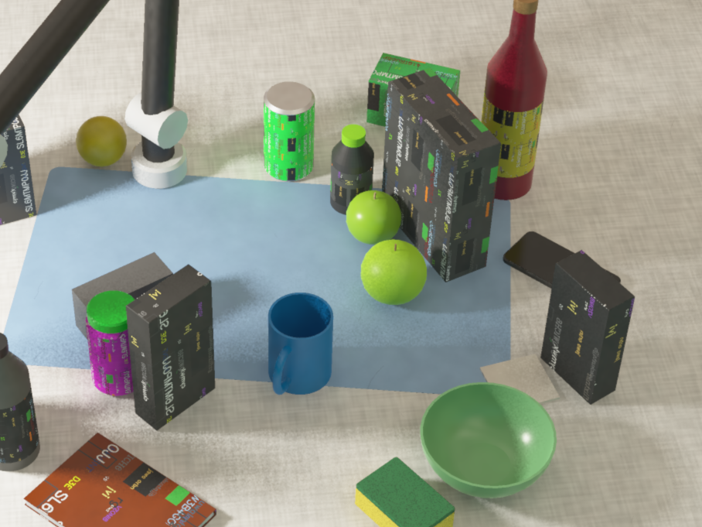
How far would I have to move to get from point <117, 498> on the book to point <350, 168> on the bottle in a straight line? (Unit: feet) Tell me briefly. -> The distance is about 1.8ft.
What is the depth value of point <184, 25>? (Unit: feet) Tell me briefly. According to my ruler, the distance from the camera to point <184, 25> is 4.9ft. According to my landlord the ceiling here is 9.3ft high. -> 4.9ft, as you mentioned.
